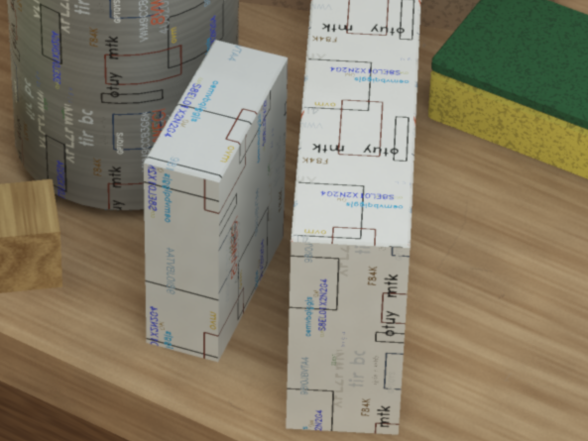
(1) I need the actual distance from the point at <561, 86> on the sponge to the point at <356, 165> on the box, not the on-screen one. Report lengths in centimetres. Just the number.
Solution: 15.1
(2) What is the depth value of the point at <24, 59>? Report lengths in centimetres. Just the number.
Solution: 115.4
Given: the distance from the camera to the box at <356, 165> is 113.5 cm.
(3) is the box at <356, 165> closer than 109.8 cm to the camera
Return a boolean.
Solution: False
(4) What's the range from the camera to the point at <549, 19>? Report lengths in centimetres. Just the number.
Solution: 129.6
